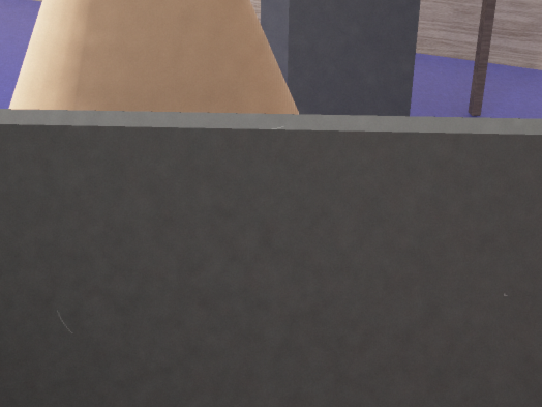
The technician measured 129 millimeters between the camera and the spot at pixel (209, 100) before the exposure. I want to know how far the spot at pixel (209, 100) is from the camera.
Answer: 129 millimeters.
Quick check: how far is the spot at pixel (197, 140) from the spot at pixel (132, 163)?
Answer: 7 millimeters.
